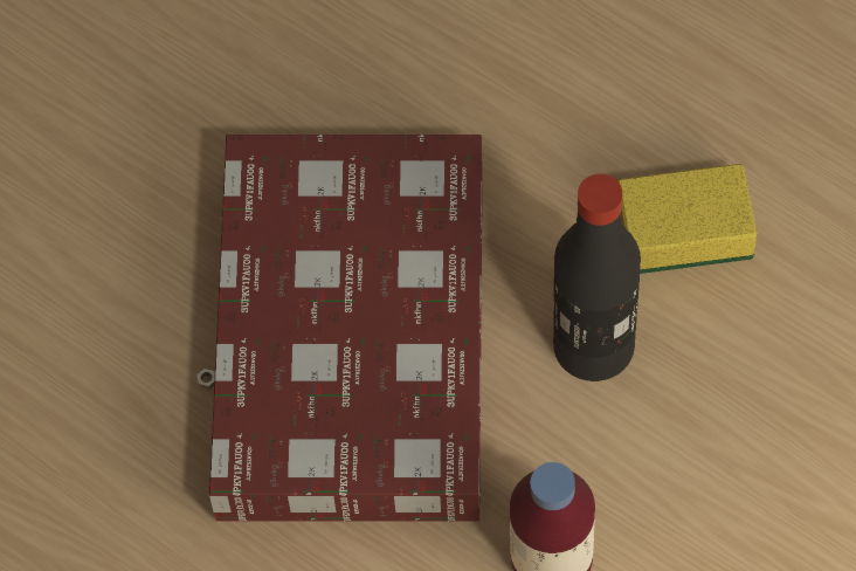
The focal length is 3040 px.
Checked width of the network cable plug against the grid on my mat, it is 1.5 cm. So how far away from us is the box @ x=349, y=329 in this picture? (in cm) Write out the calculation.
Actual size ≈ 18.8 cm
Edges: (218, 327), (480, 329)
Size in pixels = √((480 − 218)² + (329 − 327)²) = 262 px
Distance = focal length × actual size / size in pixels = 3040 × 18.8 / 262 = 218.1 cm
